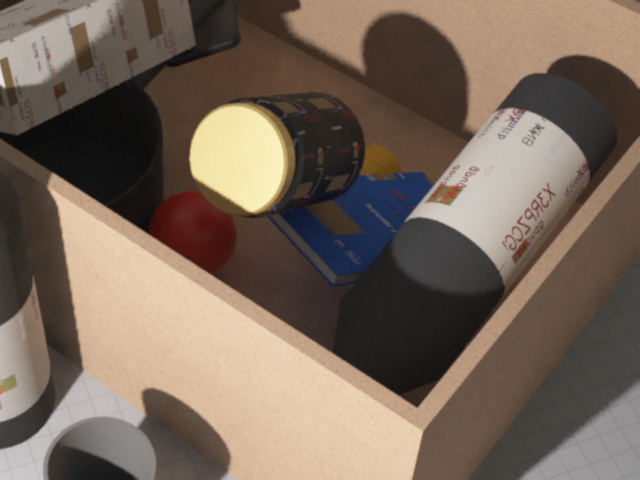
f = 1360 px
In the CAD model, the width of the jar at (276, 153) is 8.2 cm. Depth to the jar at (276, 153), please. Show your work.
Physical span = 8.2 cm (given)
Opposite edges: (272, 95), (282, 211)
Span in the image = sqrt((282 - 272)**2 + (211 - 95)**2) = 116 px
Depth = focal length * physical span / span in the image = 1360 * 8.2 / 116 = 96.1 cm
